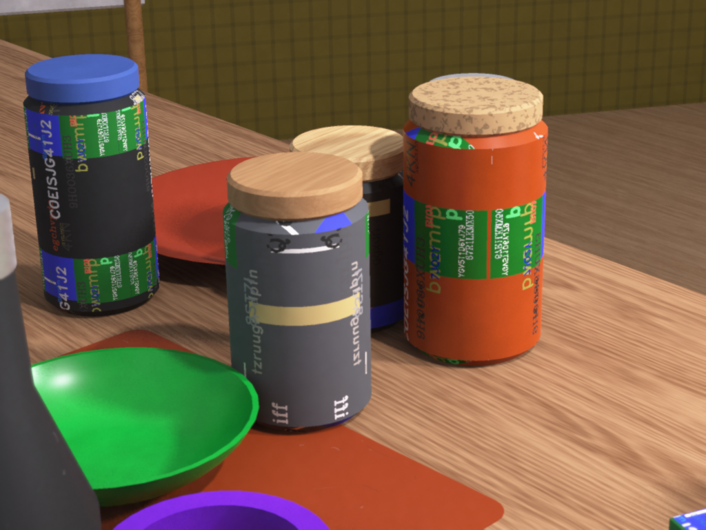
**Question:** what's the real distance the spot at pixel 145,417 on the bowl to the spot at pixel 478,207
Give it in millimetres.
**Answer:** 208 millimeters

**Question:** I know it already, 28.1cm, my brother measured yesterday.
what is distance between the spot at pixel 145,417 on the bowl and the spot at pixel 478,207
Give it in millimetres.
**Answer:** 281 millimeters

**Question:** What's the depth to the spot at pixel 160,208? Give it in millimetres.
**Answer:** 1372 millimeters

